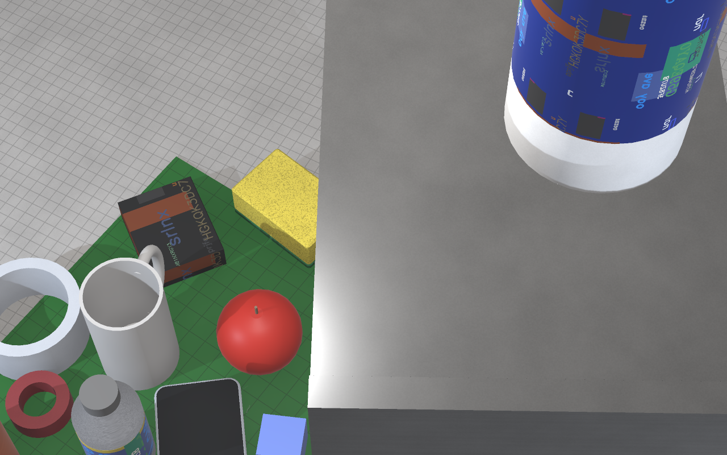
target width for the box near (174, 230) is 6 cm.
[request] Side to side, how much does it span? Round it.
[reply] 7 cm
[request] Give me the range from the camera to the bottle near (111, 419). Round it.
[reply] 103 cm
